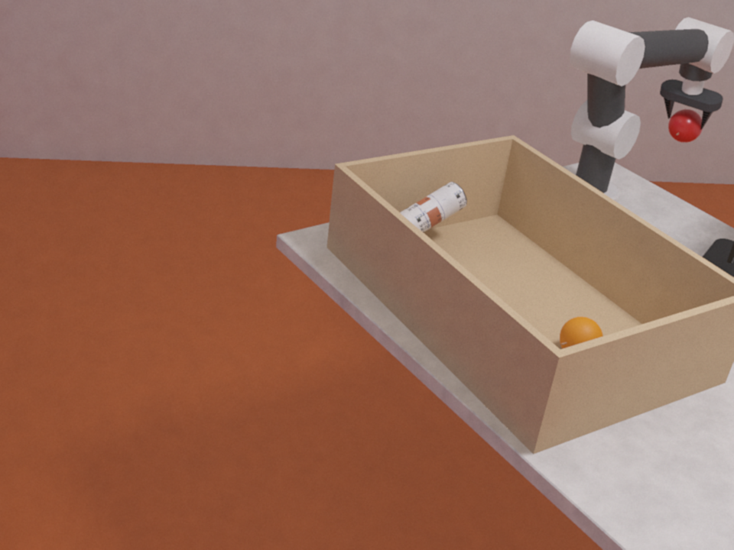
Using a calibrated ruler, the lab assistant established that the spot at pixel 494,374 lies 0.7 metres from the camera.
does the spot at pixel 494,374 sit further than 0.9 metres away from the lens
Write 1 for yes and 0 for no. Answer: 0
